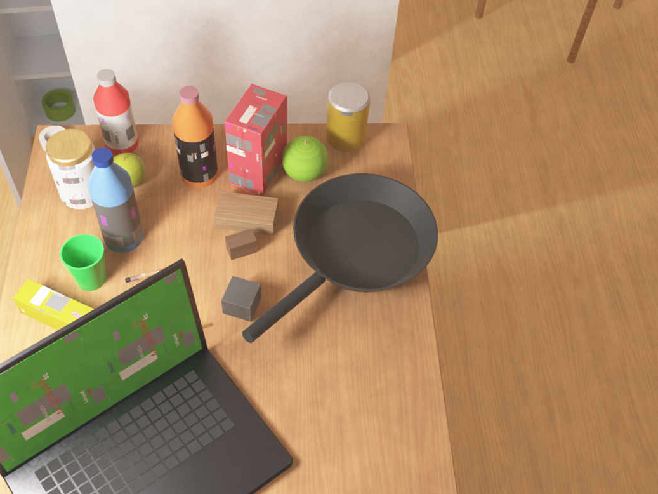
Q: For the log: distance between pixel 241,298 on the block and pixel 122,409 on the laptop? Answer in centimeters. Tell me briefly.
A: 24.3 cm or so.
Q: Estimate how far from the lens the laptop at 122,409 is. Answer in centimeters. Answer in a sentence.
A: It's 120.8 cm away.
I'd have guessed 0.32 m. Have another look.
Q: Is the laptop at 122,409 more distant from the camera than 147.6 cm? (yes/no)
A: No.
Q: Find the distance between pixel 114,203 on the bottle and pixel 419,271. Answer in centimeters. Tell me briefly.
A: Roughly 49 cm.
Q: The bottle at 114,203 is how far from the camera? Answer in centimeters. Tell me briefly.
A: About 127.5 cm from the camera.
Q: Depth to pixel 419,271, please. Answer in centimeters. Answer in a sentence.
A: The depth is 133.2 cm.
